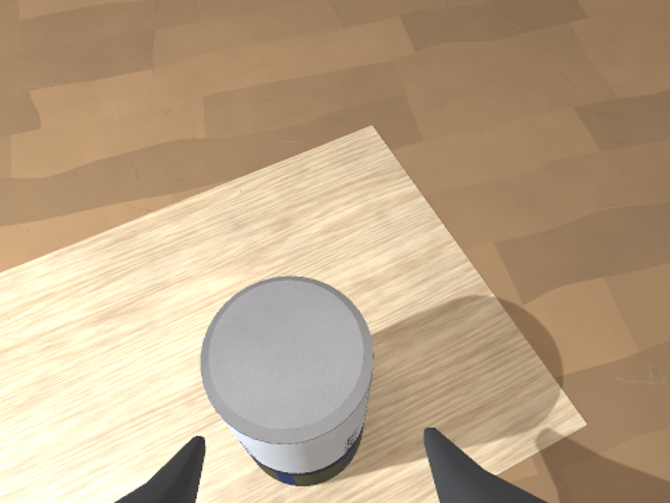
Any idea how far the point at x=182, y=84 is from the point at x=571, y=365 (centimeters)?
35.3
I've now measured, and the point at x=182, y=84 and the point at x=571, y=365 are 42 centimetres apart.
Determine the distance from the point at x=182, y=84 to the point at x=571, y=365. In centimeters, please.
42
